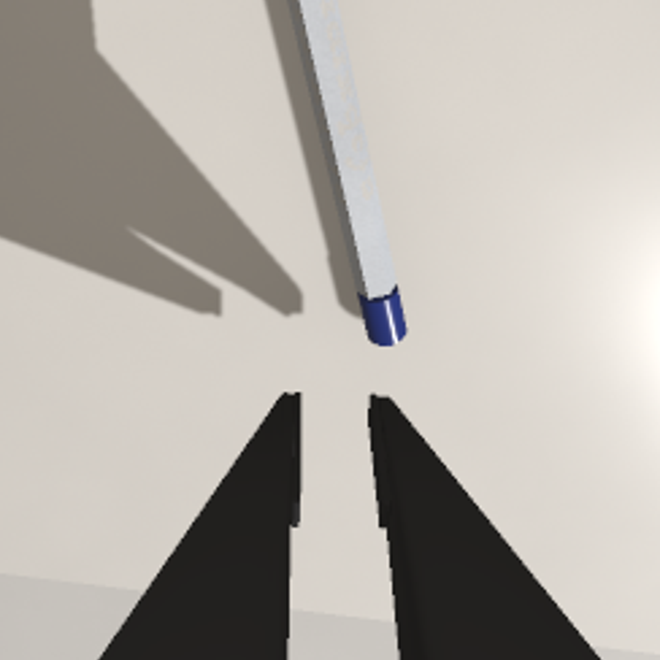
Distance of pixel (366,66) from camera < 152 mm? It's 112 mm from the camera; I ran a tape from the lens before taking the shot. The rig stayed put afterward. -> Yes.
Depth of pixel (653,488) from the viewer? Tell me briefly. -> Depth: 172 mm.
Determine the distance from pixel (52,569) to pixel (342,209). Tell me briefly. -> I get 111 mm.
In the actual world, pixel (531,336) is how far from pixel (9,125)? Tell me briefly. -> It comes to 106 mm.
